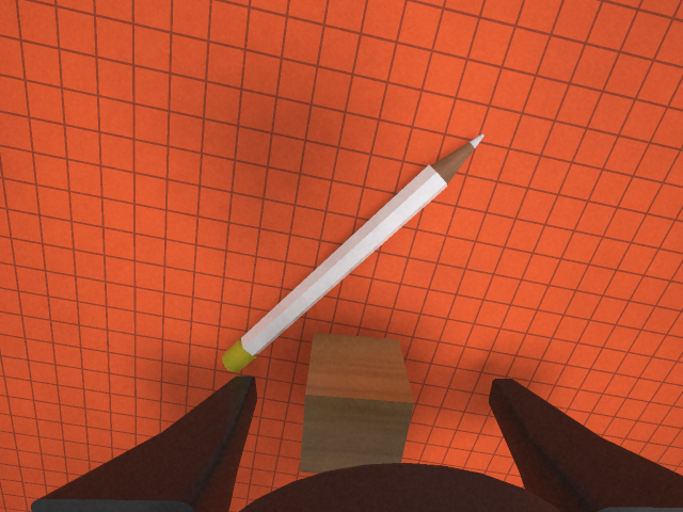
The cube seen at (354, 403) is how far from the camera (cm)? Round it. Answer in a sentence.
It's about 9 cm away.
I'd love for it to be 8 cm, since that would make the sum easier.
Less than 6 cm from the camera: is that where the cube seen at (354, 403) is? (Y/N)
N
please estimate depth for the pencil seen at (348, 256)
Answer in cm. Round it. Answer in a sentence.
The depth is 10 cm.
